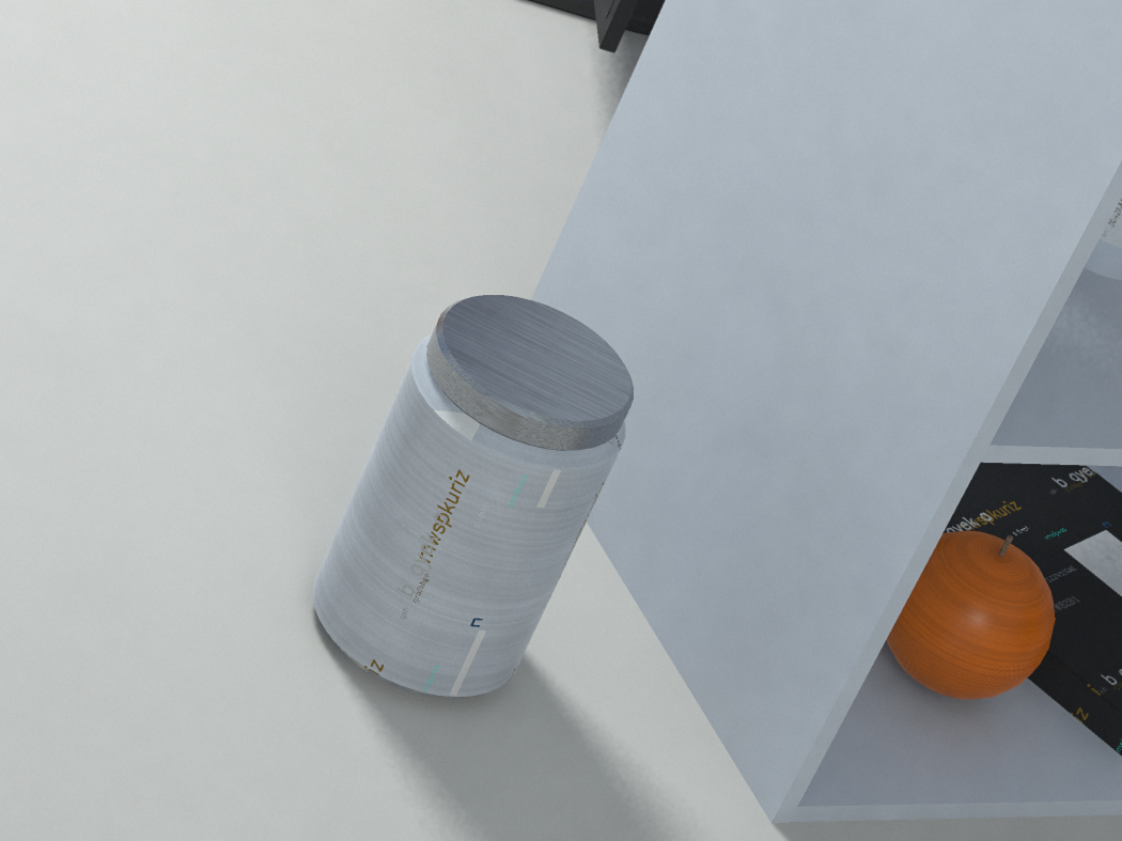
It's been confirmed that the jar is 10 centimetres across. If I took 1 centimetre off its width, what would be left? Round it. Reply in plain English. It works out to 9 centimetres.
